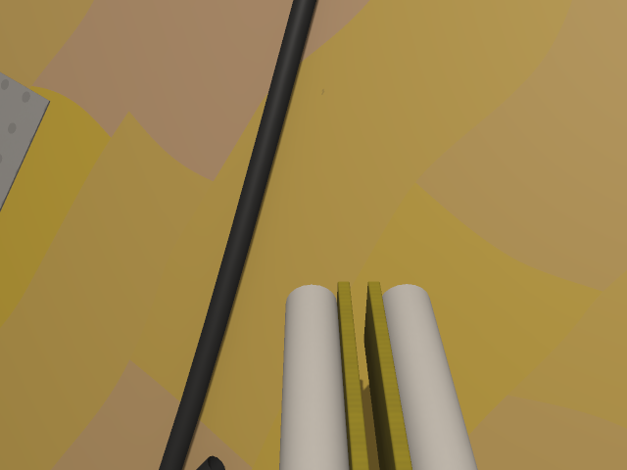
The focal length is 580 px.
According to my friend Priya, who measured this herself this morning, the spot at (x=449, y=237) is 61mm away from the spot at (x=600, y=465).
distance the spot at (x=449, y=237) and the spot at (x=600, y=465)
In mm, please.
61mm

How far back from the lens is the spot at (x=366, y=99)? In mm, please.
approx. 158mm

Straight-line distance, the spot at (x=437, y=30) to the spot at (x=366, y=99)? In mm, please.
approx. 25mm

